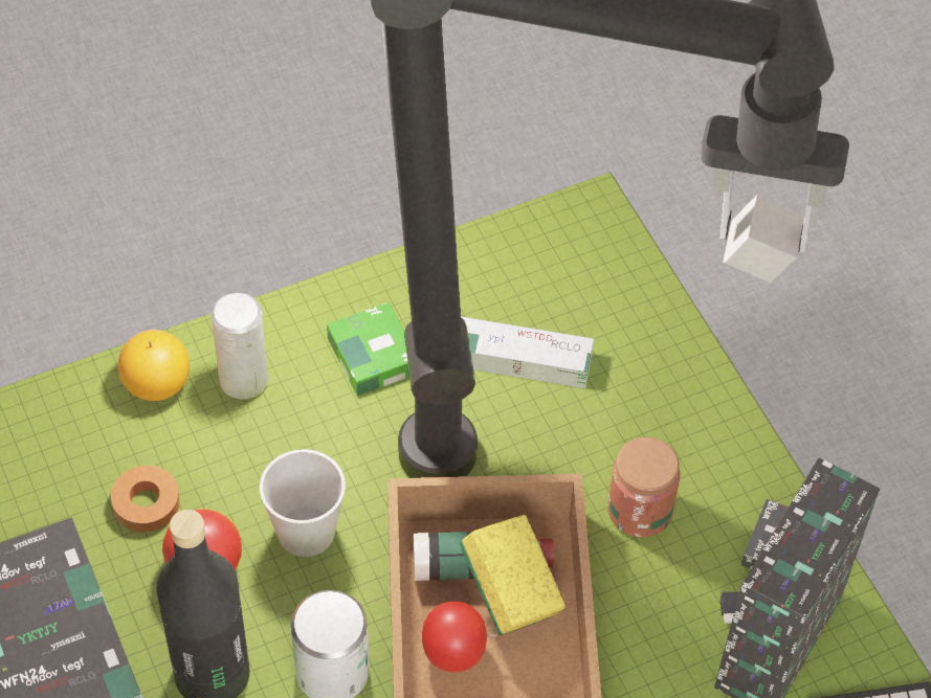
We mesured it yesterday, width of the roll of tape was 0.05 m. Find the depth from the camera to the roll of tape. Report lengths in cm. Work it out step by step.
Real size ≈ 5.0 cm (as stated)
Edges: (112, 505), (178, 491)
Apparent size = √((178 − 112)² + (505 − 491)²) = 67 px
Focal length ≈ 2160 px
Distance from the camera = focal length × real size / apparent size = 2160 × 5.0 / 67 = 161.2 cm
